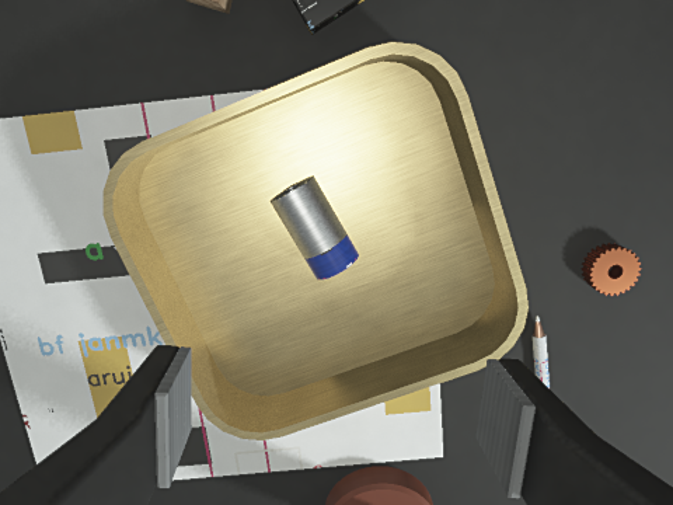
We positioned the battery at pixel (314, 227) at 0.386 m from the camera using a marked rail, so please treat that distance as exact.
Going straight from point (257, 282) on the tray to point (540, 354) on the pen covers 0.252 m.
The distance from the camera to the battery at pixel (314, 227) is 0.386 m.
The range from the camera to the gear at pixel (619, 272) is 0.439 m.
